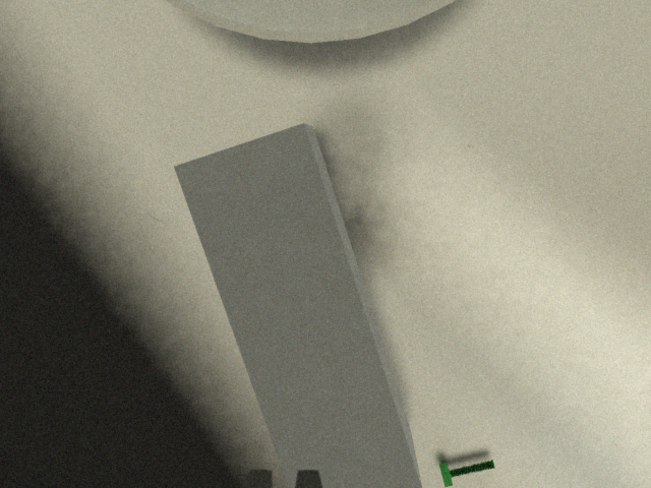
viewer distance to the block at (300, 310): 21.1 centimetres
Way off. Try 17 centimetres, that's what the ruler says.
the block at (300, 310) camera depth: 17 centimetres
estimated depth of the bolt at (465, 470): 21.2 centimetres
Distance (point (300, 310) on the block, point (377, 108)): 7.2 centimetres
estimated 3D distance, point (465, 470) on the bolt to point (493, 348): 4.4 centimetres
